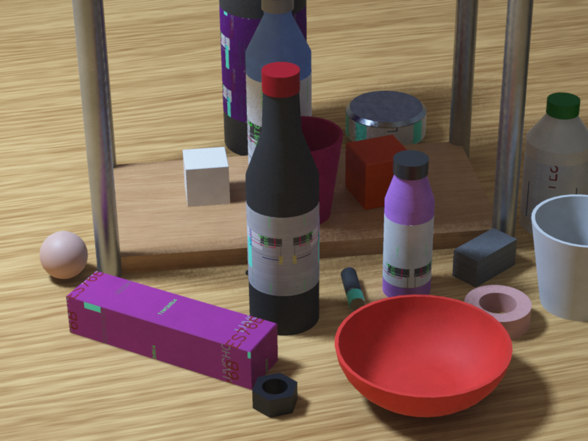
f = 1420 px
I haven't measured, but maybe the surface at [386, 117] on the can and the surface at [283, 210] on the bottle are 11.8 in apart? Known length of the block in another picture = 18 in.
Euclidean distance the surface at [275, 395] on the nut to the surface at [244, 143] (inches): 16.9
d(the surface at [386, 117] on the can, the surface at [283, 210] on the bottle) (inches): 14.5
